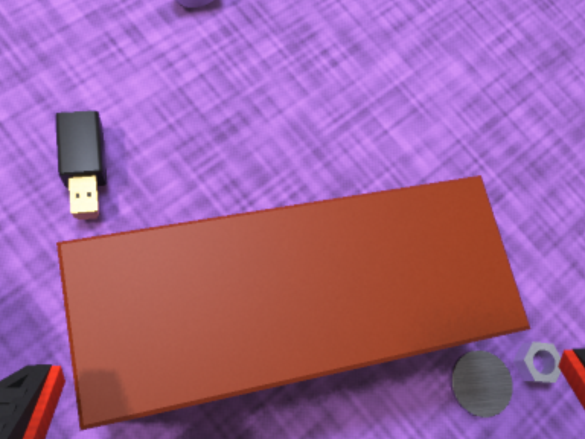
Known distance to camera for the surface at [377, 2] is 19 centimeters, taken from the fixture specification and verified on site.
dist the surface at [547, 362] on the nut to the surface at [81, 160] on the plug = 13.8 centimeters
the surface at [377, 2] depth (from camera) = 19 centimeters
